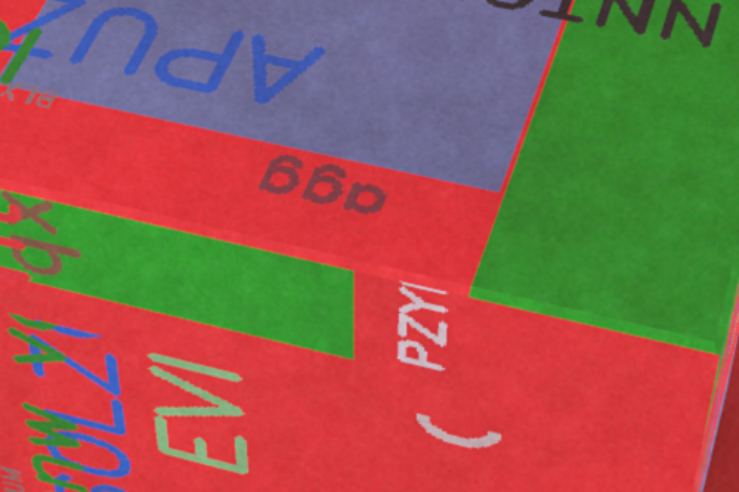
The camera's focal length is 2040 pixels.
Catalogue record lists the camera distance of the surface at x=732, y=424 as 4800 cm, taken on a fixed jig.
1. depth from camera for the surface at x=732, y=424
That 4800 cm doesn't fit this picture. I'd estimate 28.8 cm.
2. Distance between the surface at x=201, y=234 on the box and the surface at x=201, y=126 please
approx. 1.5 cm
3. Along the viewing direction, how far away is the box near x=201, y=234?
approx. 20.5 cm
